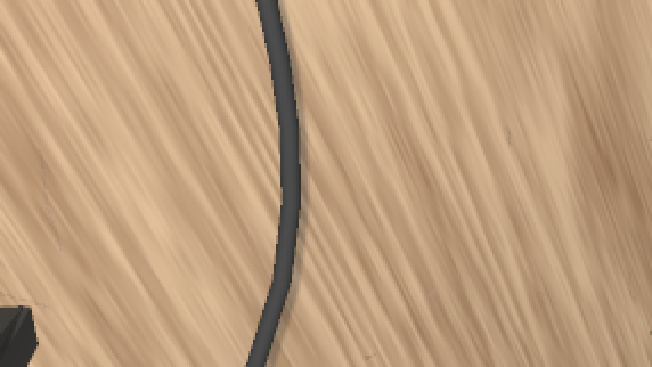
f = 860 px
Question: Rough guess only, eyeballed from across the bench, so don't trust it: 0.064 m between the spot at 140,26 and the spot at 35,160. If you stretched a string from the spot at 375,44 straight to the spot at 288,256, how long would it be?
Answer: 0.077 m

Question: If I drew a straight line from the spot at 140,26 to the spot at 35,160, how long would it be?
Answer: 0.053 m

